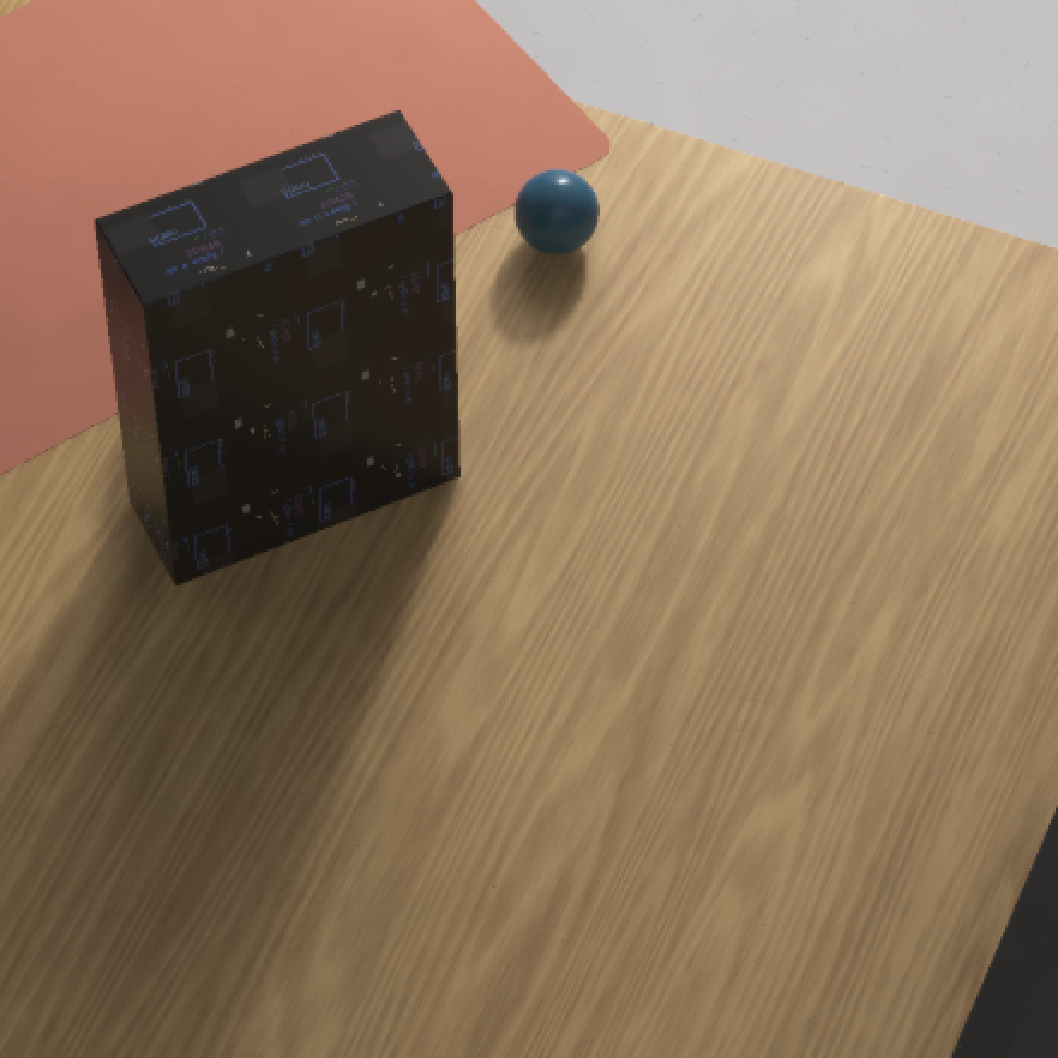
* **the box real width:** 17 cm
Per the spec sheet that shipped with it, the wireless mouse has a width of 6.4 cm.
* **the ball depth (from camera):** 210 cm
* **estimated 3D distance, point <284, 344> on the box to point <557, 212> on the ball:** 24 cm
